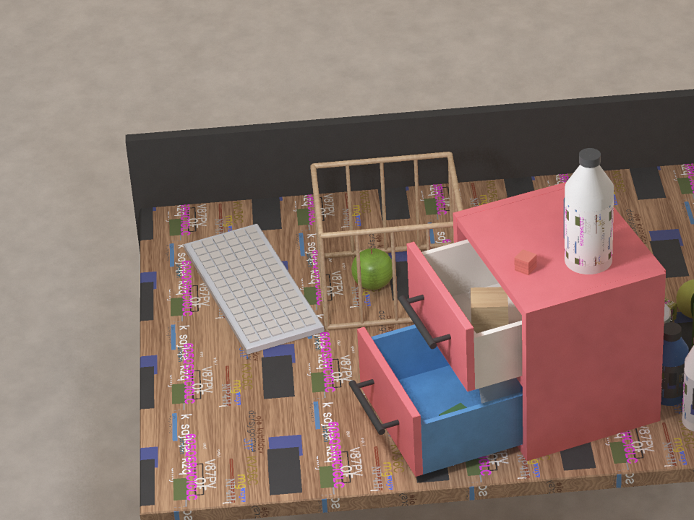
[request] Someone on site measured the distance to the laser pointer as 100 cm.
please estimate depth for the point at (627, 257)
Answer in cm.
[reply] 344 cm.
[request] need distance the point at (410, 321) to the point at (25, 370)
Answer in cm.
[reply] 119 cm.
